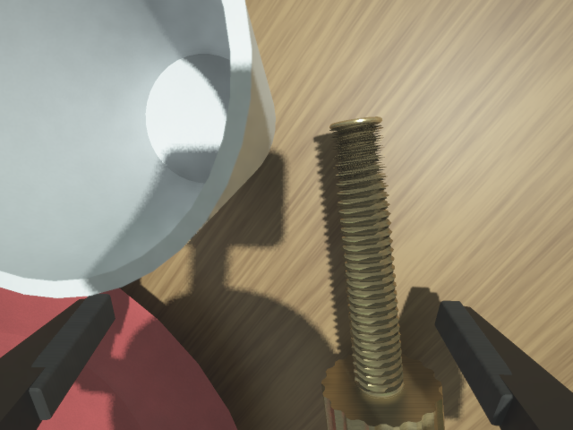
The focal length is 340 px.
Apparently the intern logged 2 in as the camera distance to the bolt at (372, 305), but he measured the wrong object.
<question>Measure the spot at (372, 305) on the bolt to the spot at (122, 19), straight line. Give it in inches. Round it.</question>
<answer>4 in</answer>
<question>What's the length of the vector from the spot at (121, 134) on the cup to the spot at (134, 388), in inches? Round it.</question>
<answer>4 in</answer>
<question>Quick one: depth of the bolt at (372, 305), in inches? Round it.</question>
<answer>4 in</answer>
